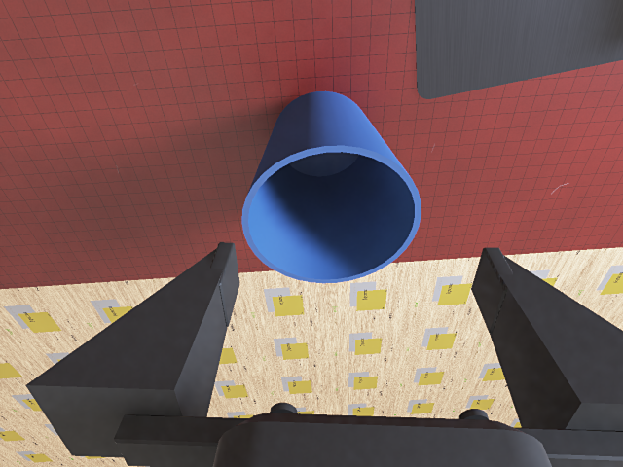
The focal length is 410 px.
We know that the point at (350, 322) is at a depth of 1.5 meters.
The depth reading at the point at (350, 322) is 1.5 meters.
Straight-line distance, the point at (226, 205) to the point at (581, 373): 0.191 meters.
